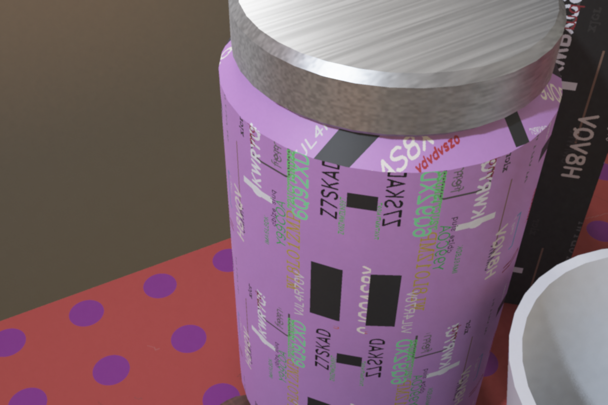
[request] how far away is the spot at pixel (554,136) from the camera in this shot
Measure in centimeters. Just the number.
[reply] 23.8
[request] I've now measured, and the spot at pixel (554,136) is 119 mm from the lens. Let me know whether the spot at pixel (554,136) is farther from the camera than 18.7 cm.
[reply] Nope.
